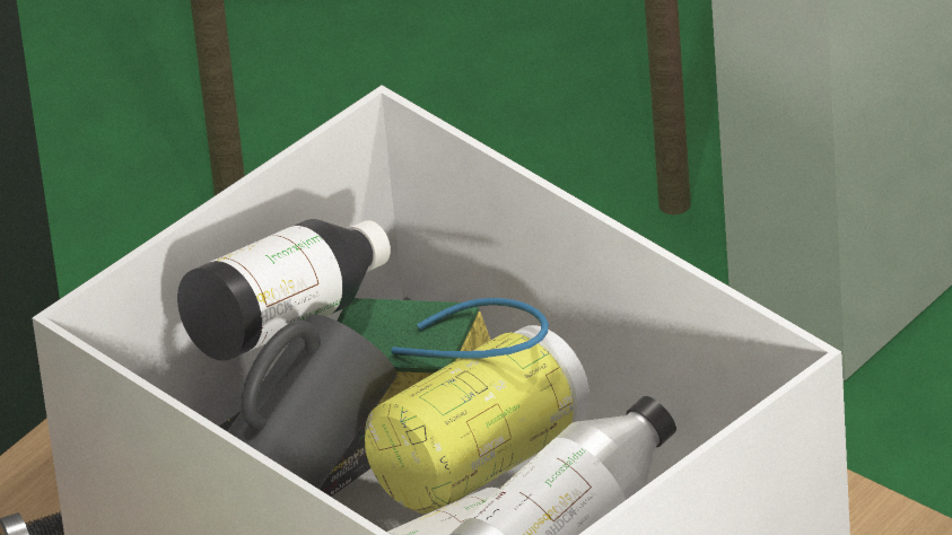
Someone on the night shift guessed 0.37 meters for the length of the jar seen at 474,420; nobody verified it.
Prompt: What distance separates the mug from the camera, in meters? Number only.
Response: 4.29

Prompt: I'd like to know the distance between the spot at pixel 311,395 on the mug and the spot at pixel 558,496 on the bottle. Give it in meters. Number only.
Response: 0.19

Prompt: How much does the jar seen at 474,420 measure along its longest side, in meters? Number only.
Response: 0.15

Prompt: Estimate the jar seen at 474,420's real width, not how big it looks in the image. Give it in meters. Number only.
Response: 0.07

